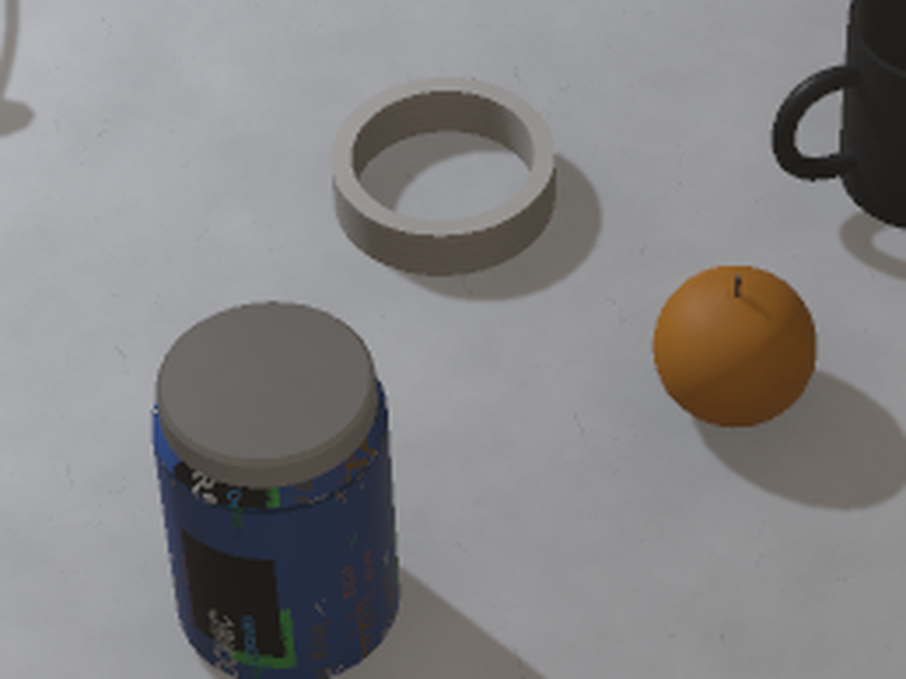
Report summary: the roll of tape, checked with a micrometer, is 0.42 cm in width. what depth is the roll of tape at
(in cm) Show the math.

0.42 cm can't be right, so I'll go by the picture.
True size: about 9.1 cm
Edges: (334, 176), (554, 176)
Size in pixels = 554 - 334 = 220 px
Focal length: about 3430 px
Depth = focal length * true size / size in pixels = 3430 * 9.1 / 220 = 141.9 cm
